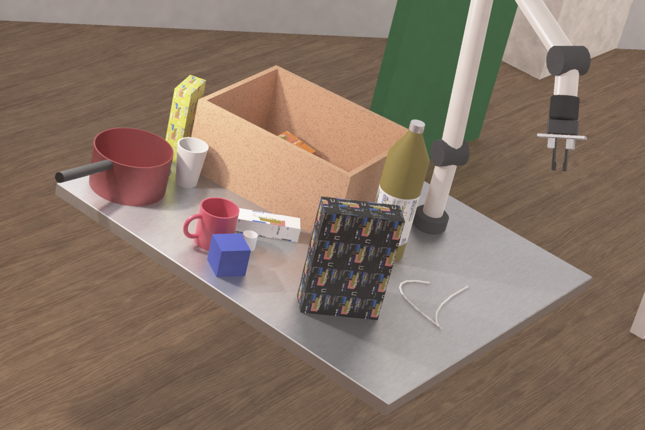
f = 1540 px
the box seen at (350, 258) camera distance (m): 2.96
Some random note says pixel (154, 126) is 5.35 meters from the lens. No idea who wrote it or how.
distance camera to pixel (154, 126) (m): 5
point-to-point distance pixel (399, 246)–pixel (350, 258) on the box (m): 0.3
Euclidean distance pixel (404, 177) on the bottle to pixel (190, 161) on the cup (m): 0.48
